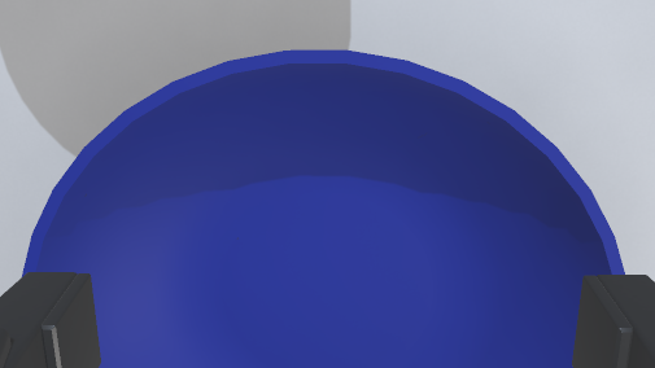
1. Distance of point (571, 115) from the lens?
20.5 centimetres
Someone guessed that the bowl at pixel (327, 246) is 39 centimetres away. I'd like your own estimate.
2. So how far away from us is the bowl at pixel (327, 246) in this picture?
21.7 centimetres
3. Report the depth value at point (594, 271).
18.5 centimetres
